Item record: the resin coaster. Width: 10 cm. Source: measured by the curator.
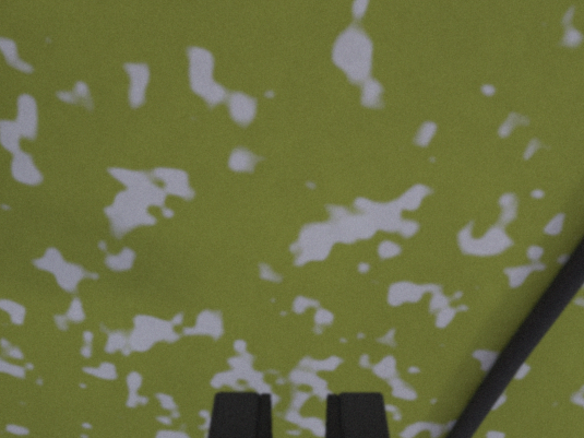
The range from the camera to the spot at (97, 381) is 12 cm.
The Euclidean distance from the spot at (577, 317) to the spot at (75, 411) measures 11 cm.
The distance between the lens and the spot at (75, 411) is 12 cm.
